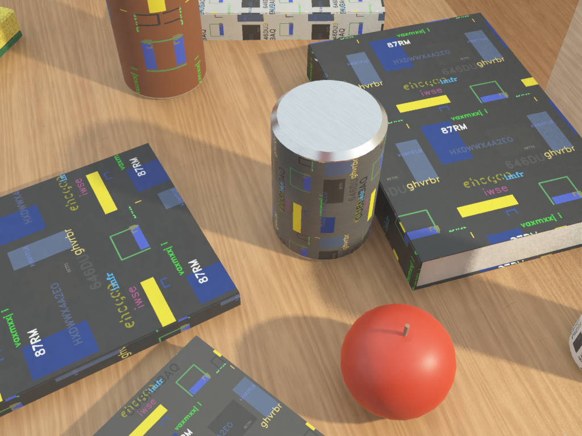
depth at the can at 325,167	41.3 cm.
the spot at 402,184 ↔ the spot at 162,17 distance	22.7 cm.
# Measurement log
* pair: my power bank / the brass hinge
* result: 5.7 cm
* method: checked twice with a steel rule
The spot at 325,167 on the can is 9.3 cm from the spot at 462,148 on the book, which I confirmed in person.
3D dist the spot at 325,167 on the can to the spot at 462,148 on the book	9.3 cm.
